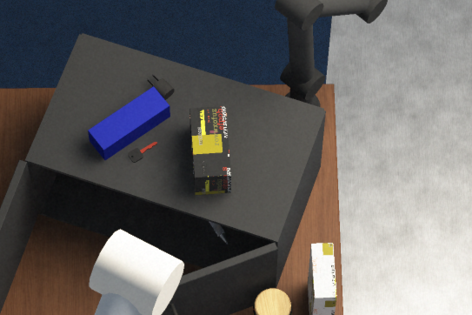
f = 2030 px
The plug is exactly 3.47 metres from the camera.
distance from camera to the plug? 3.47 metres
